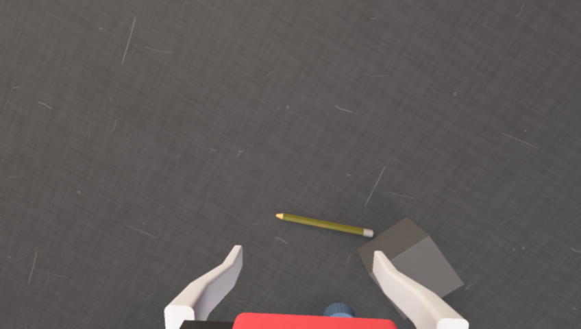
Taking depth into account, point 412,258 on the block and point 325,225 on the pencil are 7.7 cm apart.
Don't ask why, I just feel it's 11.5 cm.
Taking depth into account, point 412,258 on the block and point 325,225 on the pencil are 7.7 cm apart.
